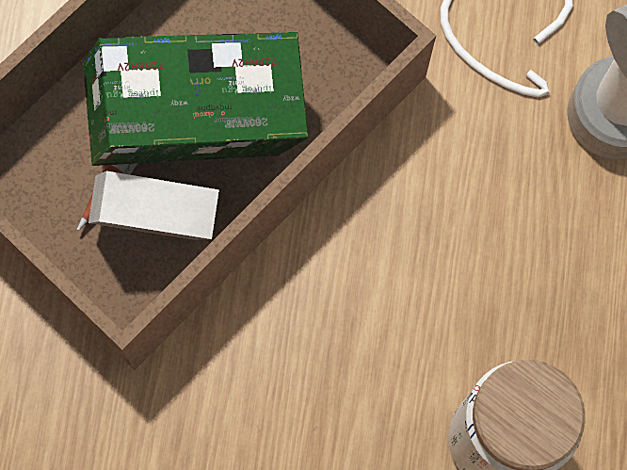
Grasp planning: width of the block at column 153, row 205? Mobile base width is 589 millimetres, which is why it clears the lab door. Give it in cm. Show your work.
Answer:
Distance ≈ 93.4 cm
Opposite edges: (149, 231), (157, 180)
Span in pixels = sqrt((157 - 149)^2 + (231 - 180)^2) = 52 px
Focal length ≈ 1410 px
True span = distance * span in pixels / focal length = 93.4 * 52 / 1410 = 3.4 cm
